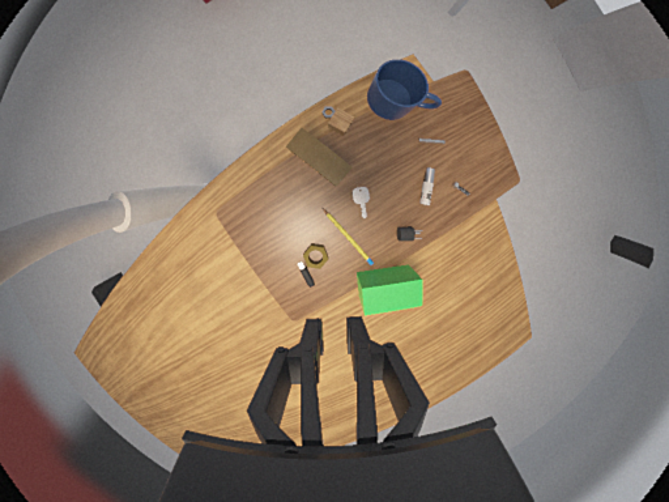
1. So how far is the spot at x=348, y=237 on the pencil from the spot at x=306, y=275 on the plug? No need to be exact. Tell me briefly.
Roughly 10 centimetres in a straight line.
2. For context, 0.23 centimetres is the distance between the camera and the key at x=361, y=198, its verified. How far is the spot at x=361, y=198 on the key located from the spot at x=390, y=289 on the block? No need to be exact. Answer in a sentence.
It's about 16 centimetres.
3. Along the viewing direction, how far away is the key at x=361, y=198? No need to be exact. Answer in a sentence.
It looks closer to 41 centimetres, so I'd double-check that 0.23 centimetres.
